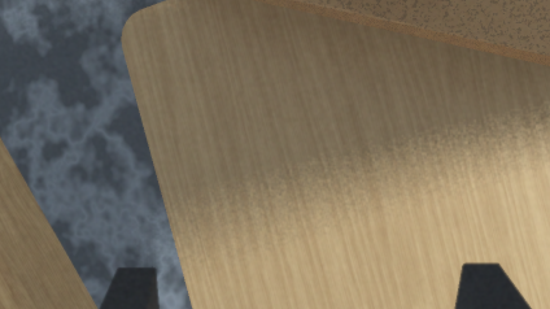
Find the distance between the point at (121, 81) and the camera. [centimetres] Approximately 33 cm.
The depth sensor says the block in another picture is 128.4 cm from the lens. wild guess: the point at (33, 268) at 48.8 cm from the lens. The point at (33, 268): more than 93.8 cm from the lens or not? yes
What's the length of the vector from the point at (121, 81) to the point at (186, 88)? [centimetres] Around 3.8 cm.
